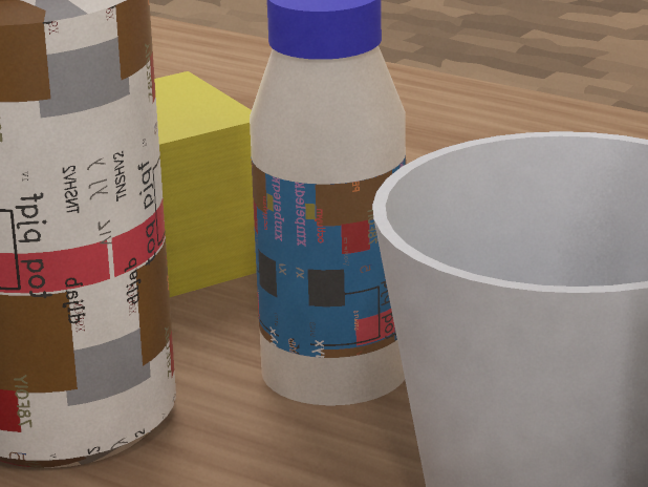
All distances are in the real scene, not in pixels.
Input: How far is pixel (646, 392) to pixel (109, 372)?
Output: 148 millimetres
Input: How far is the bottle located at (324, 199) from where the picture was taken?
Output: 537 millimetres
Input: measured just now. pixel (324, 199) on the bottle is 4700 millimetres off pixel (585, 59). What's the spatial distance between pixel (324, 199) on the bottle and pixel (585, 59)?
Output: 4700 millimetres
